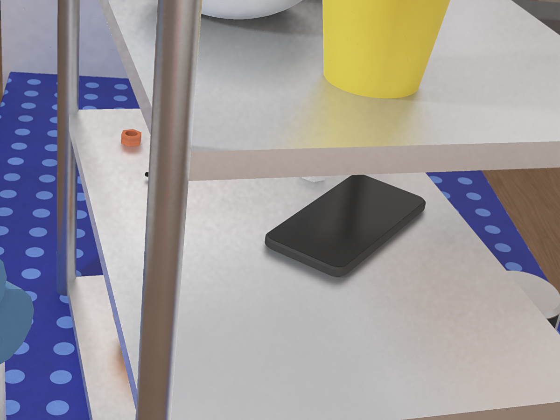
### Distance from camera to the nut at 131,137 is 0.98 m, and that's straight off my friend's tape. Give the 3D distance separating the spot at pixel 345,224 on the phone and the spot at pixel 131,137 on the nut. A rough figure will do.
0.24 m

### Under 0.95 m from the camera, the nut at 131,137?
no

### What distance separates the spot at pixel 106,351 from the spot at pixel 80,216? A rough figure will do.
0.3 m

